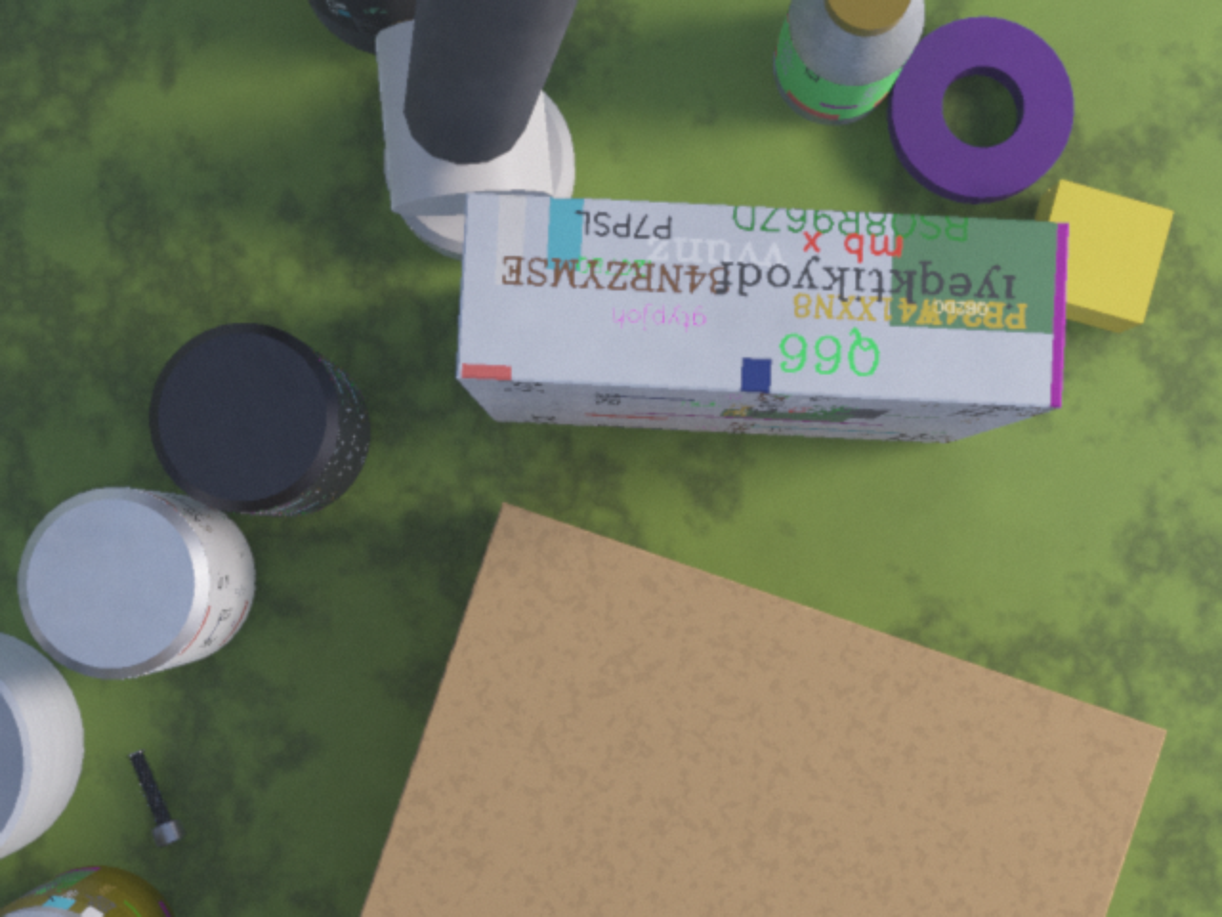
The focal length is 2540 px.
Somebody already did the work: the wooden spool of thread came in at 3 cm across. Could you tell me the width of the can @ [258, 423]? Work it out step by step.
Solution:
Distance ≈ 87.6 cm
Opposite edges: (251, 512), (269, 326)
Apparent span = √((269 - 251)² + (512 - 326)²) = 187 px
Actual span = distance × apparent span / focal length = 87.6 × 187 / 2540 = 6.4 cm
